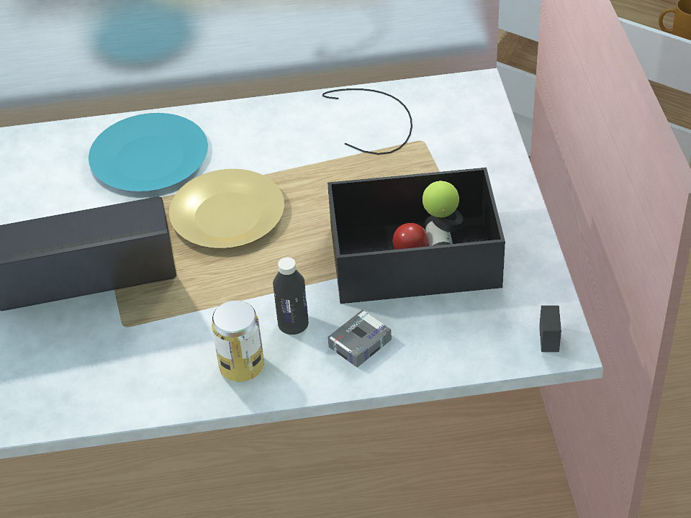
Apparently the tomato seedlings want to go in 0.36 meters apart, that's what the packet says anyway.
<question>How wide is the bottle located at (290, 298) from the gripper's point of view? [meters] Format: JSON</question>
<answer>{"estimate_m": 0.06}</answer>
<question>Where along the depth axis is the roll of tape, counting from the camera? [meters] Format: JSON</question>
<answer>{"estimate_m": 2.48}</answer>
